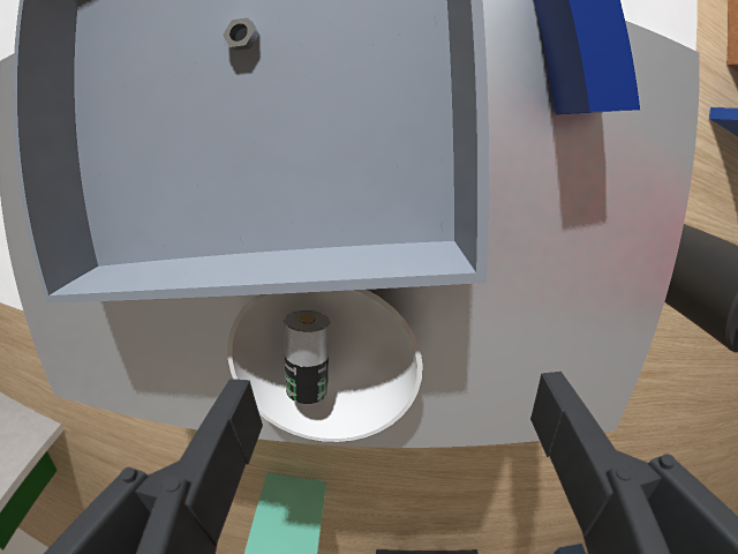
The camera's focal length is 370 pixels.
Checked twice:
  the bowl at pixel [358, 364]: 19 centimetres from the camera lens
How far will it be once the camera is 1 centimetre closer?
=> 18 centimetres
